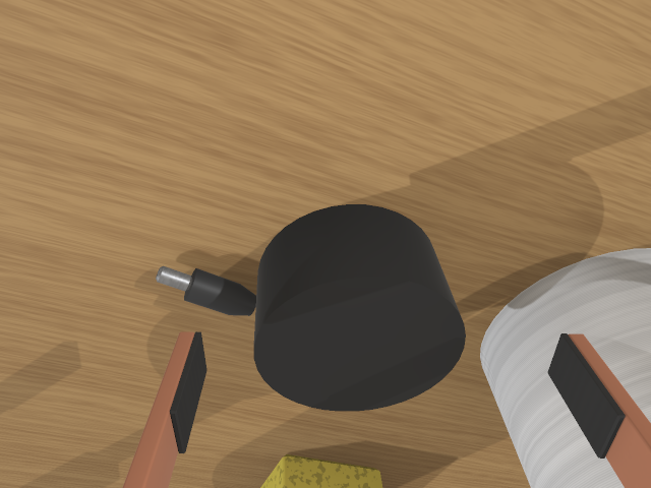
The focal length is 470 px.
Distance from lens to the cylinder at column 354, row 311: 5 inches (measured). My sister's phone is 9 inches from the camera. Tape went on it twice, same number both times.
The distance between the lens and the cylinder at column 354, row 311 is 5 inches.
